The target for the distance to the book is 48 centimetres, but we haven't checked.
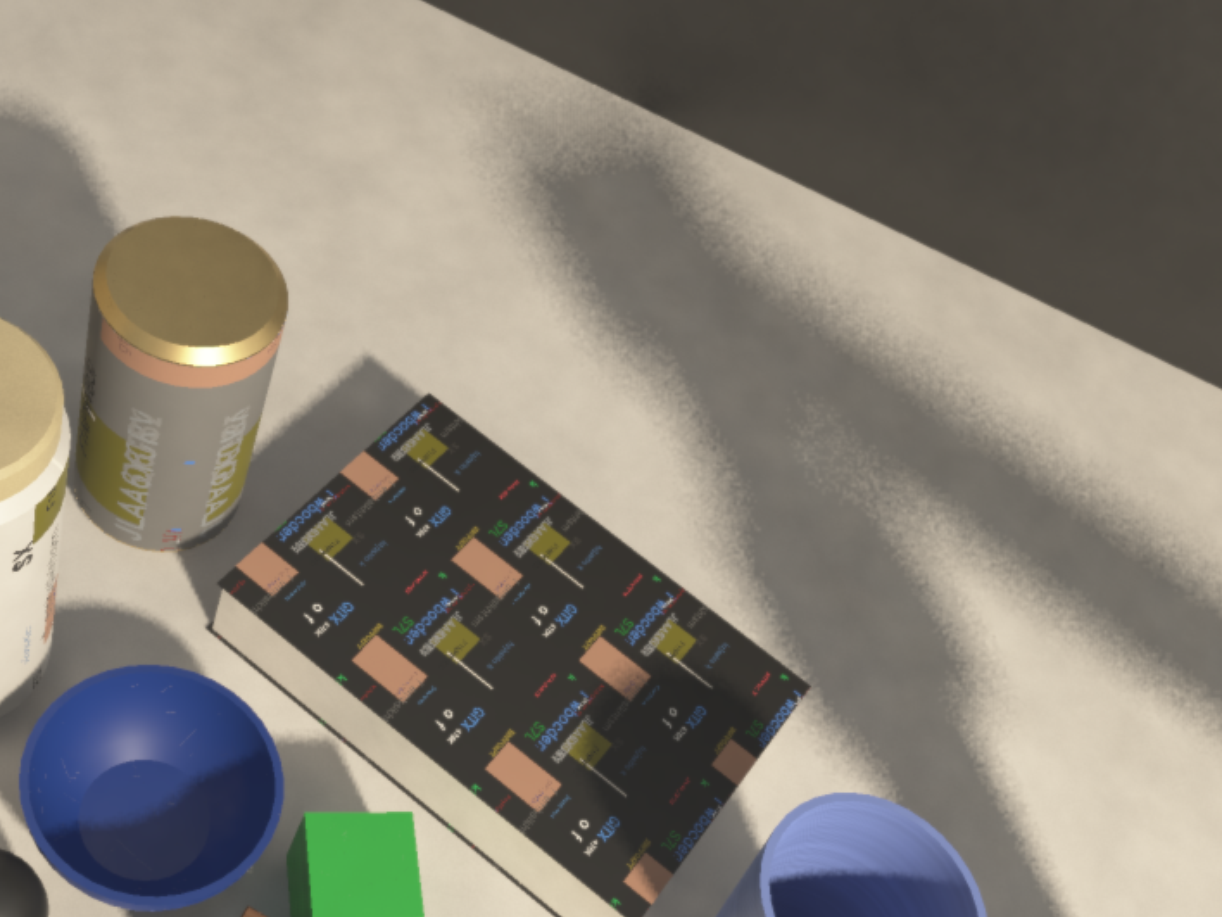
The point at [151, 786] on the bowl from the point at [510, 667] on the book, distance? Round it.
Around 14 centimetres, point to point.
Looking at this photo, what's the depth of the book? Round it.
That's 60 centimetres.
